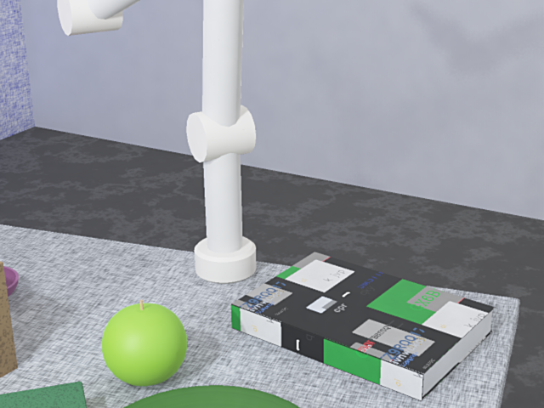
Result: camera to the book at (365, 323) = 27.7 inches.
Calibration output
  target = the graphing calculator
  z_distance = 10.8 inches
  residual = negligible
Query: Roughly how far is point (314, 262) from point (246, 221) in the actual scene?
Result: 68.4 inches.
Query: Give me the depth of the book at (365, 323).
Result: 27.7 inches.
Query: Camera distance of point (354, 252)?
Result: 92.2 inches.
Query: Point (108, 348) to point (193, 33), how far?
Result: 91.6 inches.
